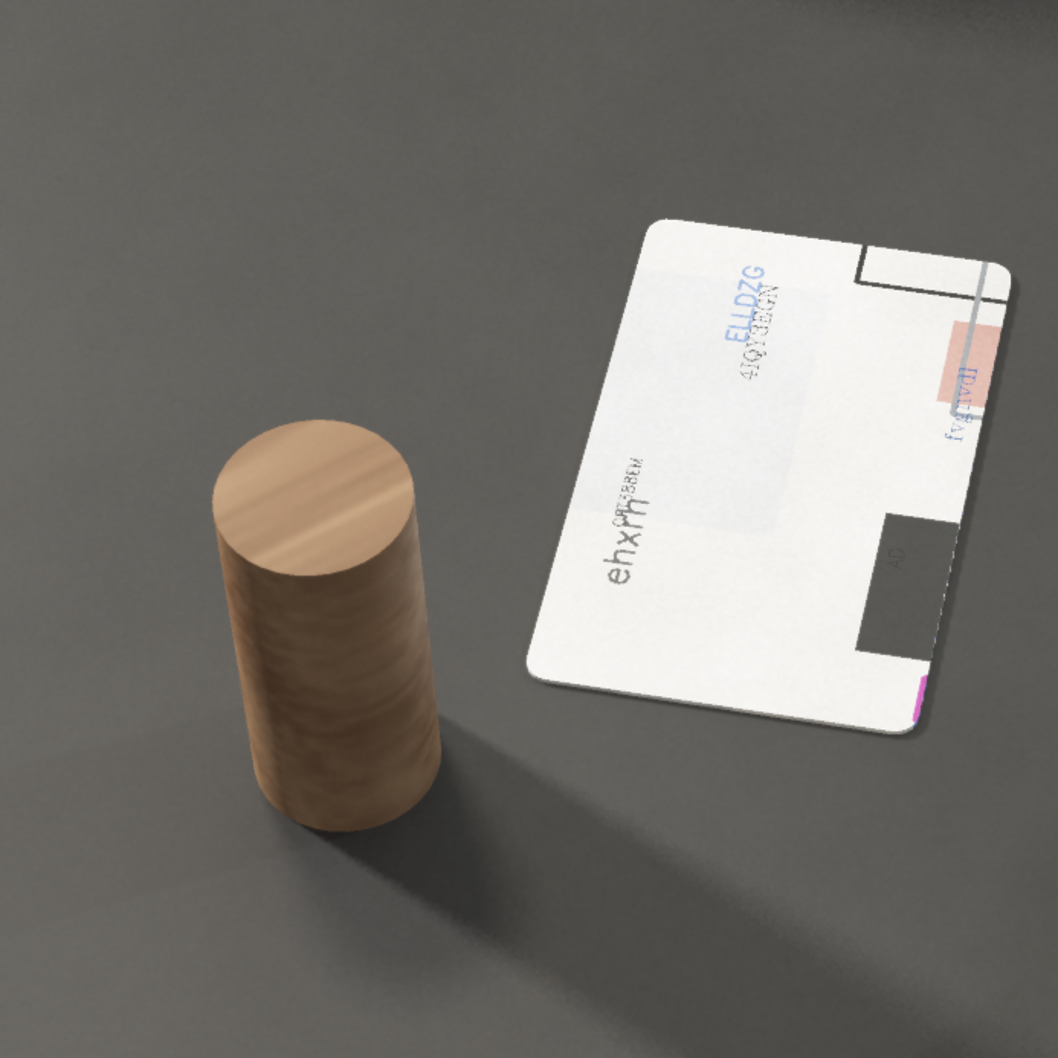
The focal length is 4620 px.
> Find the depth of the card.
65 cm
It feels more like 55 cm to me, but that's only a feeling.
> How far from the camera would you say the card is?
65 cm
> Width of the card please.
5 cm
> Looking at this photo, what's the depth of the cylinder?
58 cm
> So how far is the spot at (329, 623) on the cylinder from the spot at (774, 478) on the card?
9 cm
